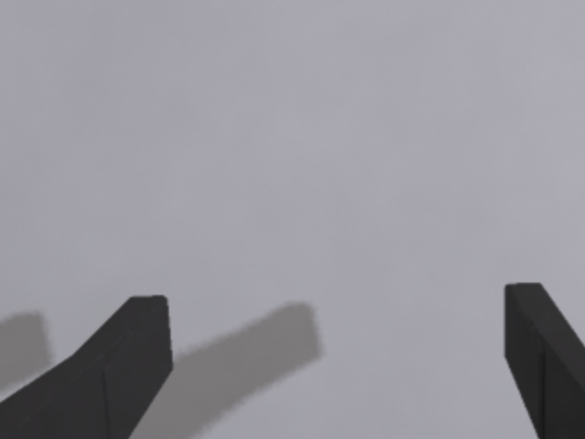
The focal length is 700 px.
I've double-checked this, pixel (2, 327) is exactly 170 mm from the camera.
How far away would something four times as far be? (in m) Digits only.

0.68

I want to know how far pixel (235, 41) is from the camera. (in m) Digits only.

0.163

